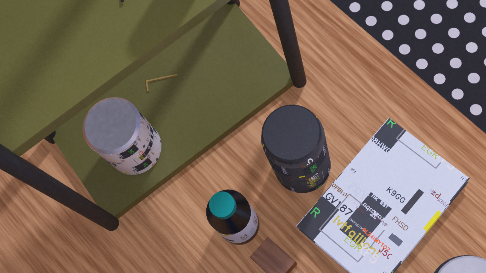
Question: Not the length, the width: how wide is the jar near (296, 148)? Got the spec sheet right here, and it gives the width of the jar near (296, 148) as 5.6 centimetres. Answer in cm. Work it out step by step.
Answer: Real size = 5.6 cm (as stated)
There's nothing to calculate: the width is 5.6 cm.
